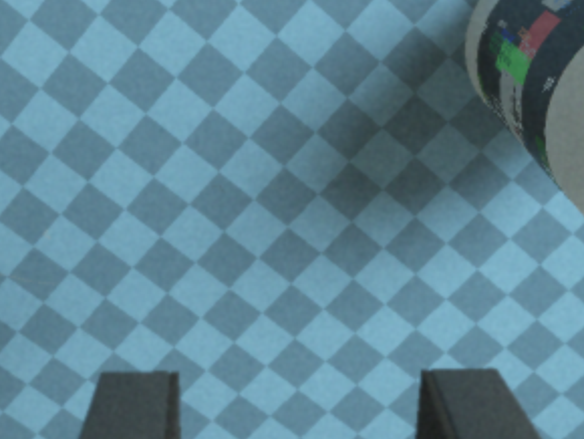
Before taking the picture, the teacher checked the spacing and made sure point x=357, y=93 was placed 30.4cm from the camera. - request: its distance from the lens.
That's 30.4cm.
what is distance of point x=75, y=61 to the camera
29.4cm from the camera.
